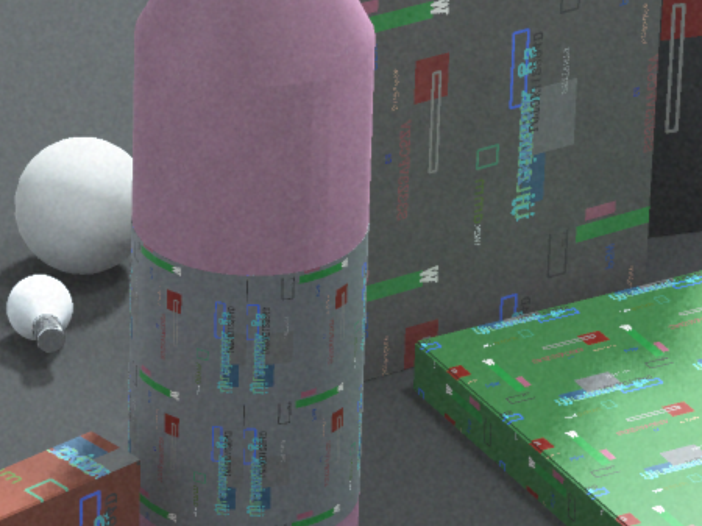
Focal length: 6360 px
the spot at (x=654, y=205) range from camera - 268 cm.
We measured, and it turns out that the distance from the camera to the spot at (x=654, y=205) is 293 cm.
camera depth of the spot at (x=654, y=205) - 293 cm.
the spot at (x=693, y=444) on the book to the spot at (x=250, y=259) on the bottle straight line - 28 cm.
